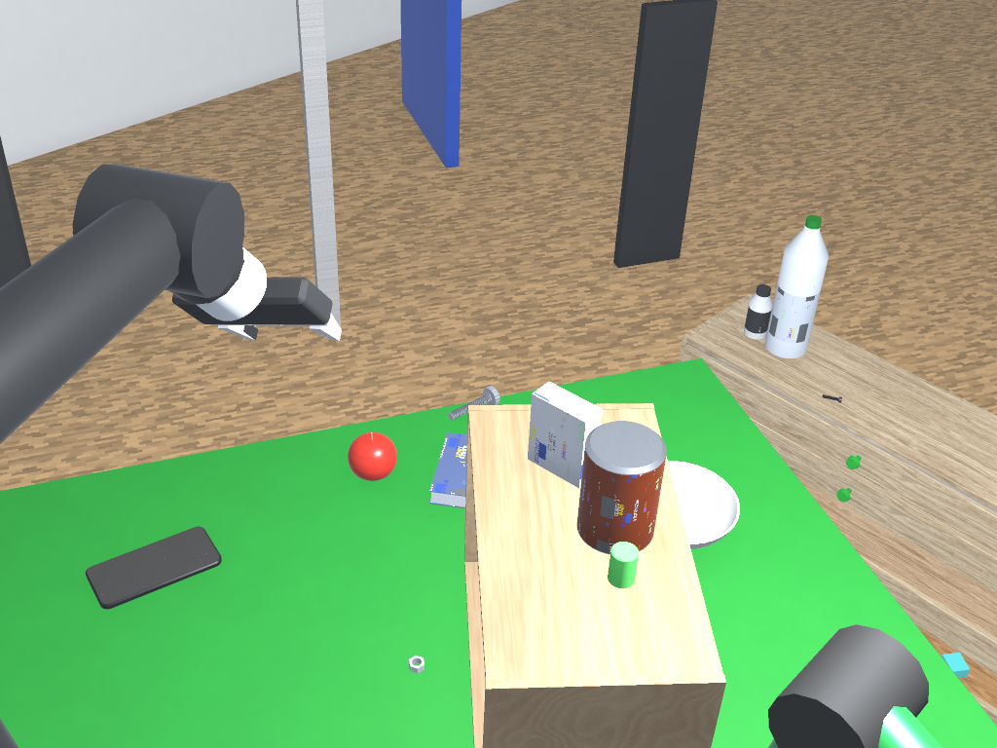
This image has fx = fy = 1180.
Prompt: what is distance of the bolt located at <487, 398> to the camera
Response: That's 65.3 inches.

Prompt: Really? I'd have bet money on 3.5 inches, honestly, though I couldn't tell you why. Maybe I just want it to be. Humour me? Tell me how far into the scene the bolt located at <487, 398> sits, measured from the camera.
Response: I'd estimate 65.3 inches.

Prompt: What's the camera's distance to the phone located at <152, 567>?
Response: About 55 inches from the camera.

